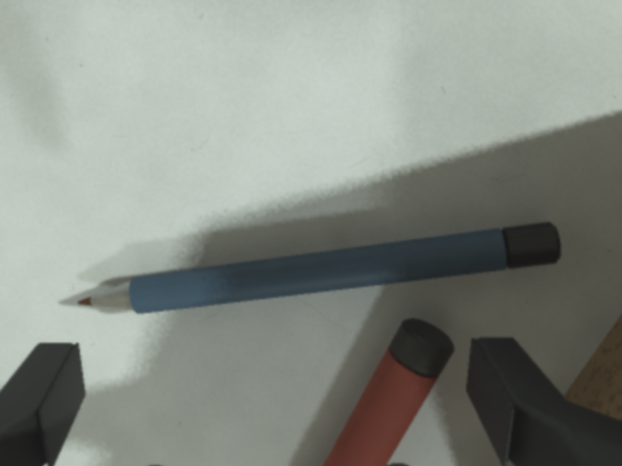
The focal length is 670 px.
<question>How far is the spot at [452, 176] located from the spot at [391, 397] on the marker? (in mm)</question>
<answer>58 mm</answer>
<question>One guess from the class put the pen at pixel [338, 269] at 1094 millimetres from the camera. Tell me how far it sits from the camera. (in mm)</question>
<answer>169 mm</answer>
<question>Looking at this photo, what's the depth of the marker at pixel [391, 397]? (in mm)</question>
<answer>173 mm</answer>
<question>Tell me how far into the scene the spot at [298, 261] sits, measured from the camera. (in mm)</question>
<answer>172 mm</answer>
